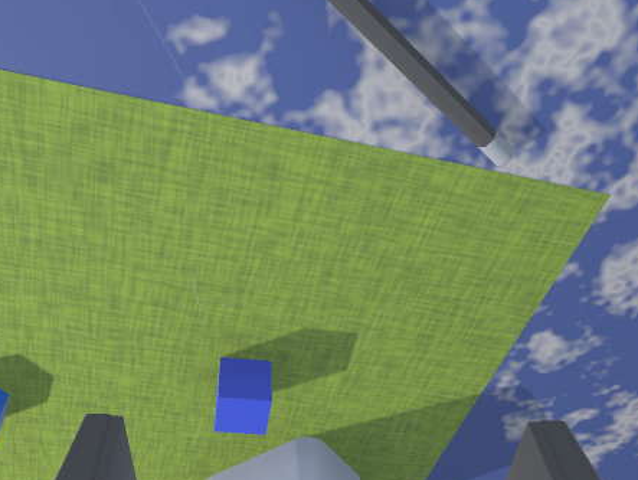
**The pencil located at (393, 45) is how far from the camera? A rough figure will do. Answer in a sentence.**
The z-distance from the camera to the pencil located at (393, 45) is 22 cm.

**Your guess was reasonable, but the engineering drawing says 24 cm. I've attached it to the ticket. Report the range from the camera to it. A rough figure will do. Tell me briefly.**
The depth of the pencil located at (393, 45) is 24 cm.

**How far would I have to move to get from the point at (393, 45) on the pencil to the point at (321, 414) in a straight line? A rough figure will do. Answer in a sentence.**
Measured point to point, the point at (393, 45) on the pencil and the point at (321, 414) are 24 cm apart.

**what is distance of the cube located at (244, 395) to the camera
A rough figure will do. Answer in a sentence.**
The cube located at (244, 395) has a depth from the camera of 32 cm.

